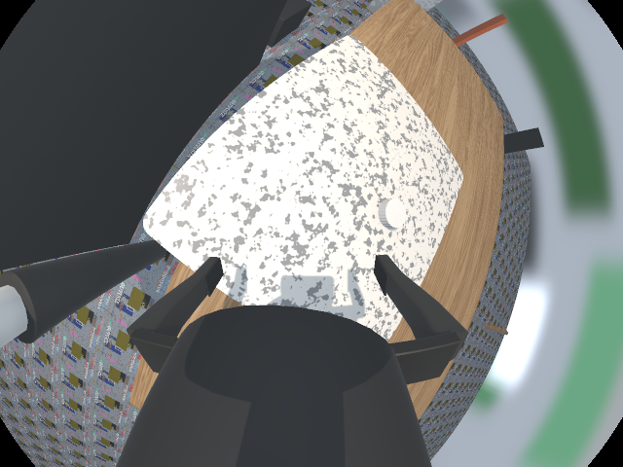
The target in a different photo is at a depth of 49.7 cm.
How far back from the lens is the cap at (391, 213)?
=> about 27.4 cm
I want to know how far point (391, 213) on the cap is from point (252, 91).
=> about 107 cm
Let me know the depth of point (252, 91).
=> about 97.2 cm
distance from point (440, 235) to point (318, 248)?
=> about 23.5 cm
